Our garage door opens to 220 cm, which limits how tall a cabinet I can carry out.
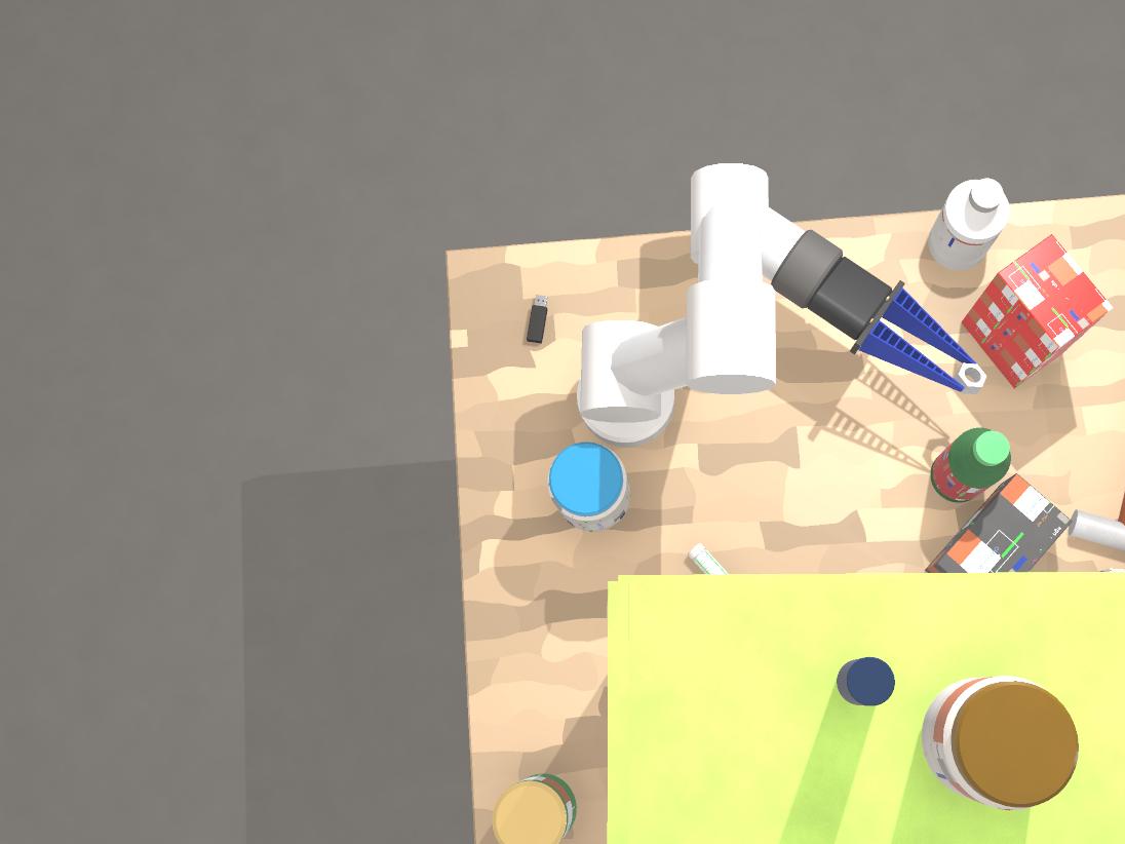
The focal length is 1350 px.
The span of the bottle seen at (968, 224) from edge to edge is 6 cm.
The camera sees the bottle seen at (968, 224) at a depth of 131 cm.
